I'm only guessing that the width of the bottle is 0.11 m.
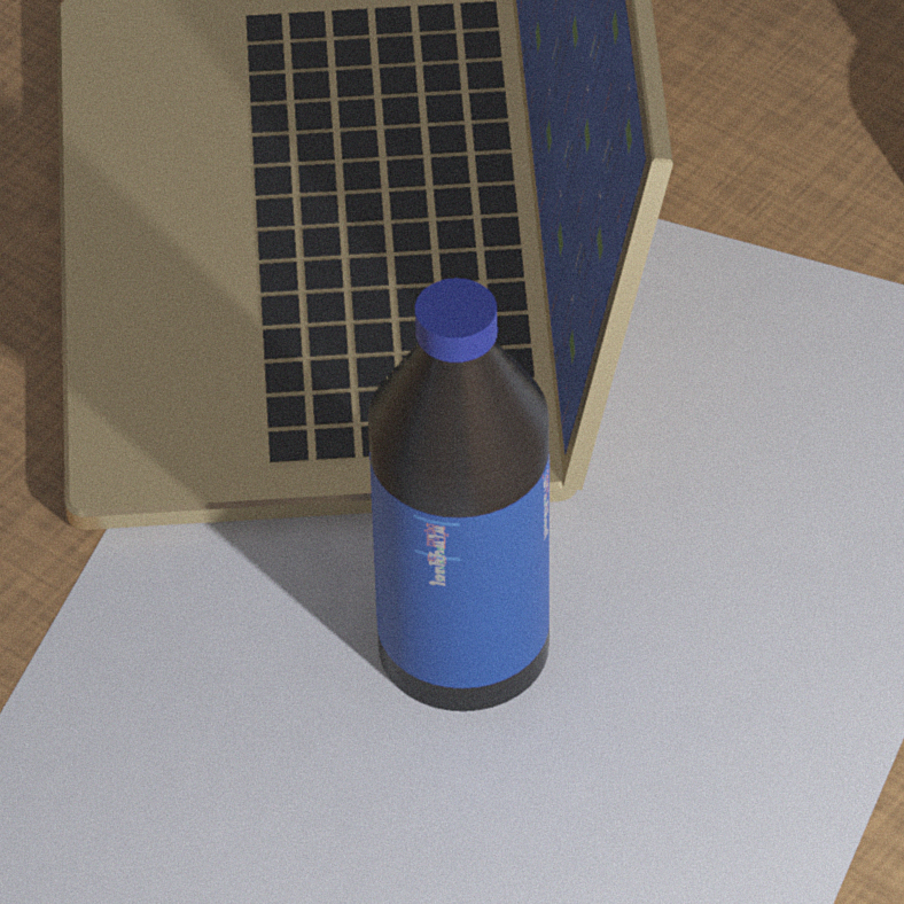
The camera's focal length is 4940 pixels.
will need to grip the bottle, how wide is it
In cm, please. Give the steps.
Distance from the camera ≈ 186.8 cm
Endpoints: (371, 497), (548, 492)
Apparent span = sqrt((548 - 371)^2 + (497 - 492)^2) = 177 px
True span = distance from the camera * apparent span / focal length = 186.8 * 177 / 4940 = 6.7 cm
